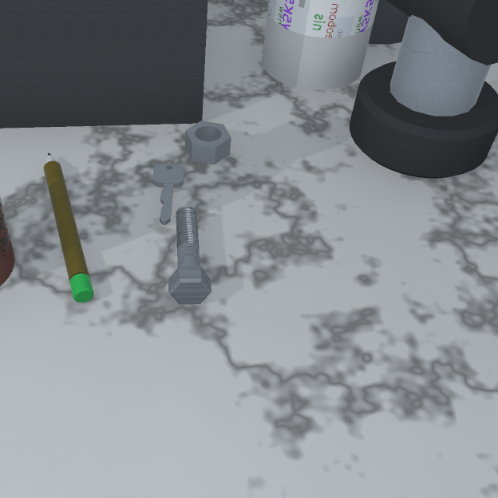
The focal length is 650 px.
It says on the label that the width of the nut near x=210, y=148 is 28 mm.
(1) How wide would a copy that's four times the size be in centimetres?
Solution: 11.2cm.
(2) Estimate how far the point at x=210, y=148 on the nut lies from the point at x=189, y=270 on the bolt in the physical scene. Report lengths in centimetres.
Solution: 11.1cm.
